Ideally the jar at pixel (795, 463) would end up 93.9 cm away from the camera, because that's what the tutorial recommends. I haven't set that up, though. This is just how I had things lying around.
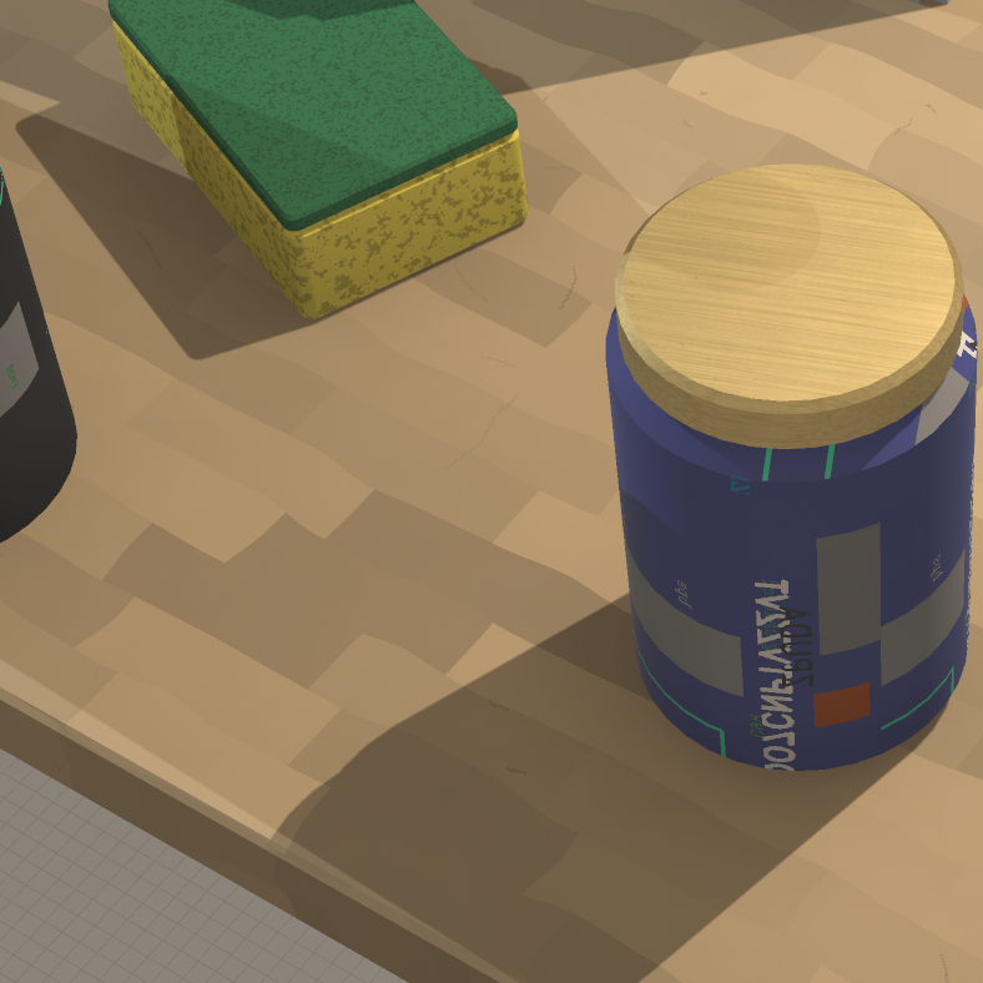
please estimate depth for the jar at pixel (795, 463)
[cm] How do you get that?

Real size ~ 8.0 cm
Opposite edges: (616, 467), (973, 467)
Size in pixels = 973 - 616 = 357 px
Focal length ~ 3150 px
Depth = focal length * real size / size in pixels = 3150 * 8.0 / 357 = 70.6 cm
